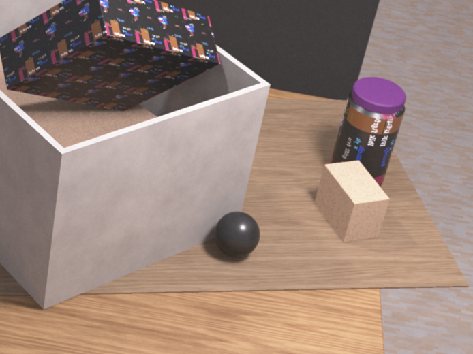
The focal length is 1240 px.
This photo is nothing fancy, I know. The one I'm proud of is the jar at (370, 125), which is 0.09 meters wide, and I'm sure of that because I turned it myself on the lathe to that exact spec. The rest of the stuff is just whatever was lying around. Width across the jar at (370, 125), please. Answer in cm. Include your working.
True size = 9.0 cm (from the question)
There's nothing to calculate: the width is 9.0 cm.
